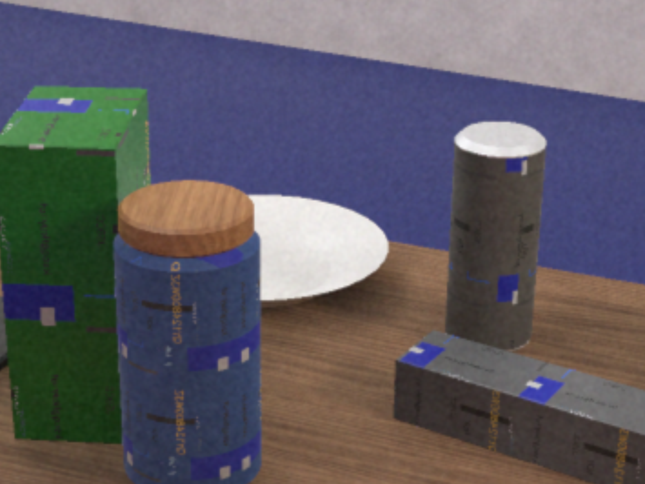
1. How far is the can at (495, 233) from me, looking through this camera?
893 mm
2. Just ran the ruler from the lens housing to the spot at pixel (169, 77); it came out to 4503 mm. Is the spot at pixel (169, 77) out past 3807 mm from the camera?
yes
